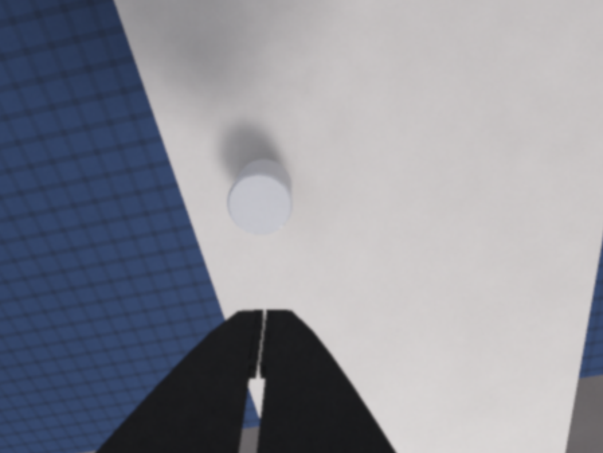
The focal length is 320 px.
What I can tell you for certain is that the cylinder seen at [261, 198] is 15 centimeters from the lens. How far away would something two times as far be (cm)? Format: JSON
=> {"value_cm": 30}
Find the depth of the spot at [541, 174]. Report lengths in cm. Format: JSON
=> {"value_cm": 19}
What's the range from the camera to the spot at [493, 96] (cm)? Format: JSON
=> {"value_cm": 17}
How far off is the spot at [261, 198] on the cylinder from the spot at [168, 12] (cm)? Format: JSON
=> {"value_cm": 10}
